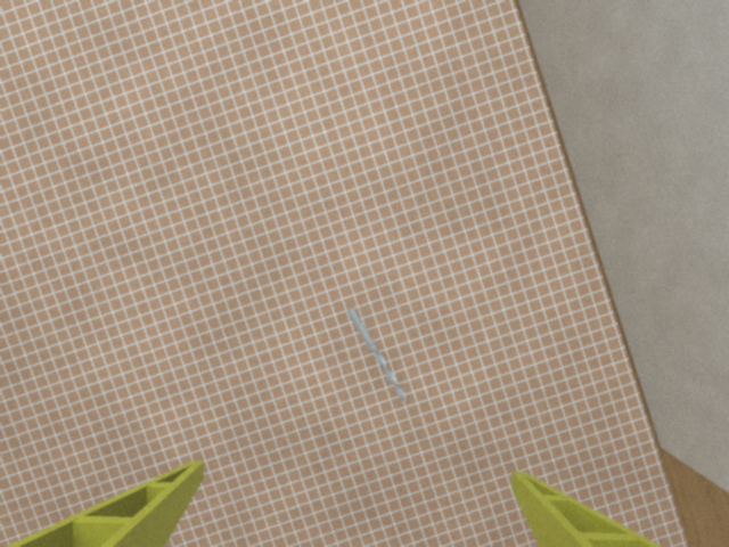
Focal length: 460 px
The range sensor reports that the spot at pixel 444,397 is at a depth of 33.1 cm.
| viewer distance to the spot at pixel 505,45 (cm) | 31.9 |
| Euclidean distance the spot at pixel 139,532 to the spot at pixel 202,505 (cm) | 28.9 |
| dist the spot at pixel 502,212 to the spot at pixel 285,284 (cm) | 16.4 |
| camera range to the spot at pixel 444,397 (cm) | 33.1 |
